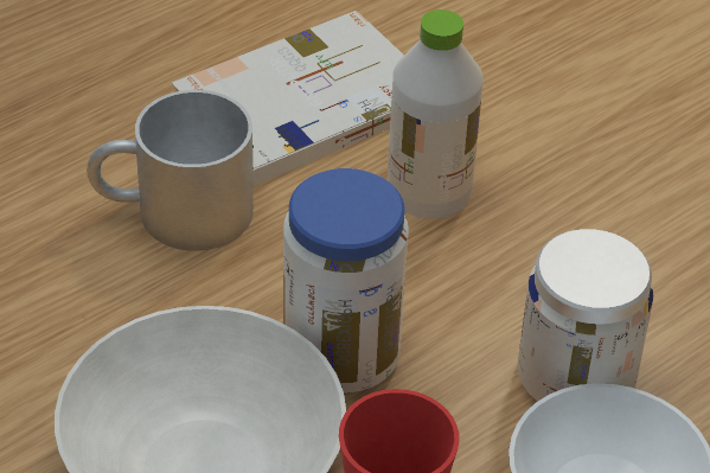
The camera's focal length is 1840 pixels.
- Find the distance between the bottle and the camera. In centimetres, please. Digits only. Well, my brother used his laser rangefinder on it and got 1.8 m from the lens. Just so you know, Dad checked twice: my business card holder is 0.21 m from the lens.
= 180
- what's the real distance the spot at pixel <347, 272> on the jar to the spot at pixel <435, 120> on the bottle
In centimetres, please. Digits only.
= 26
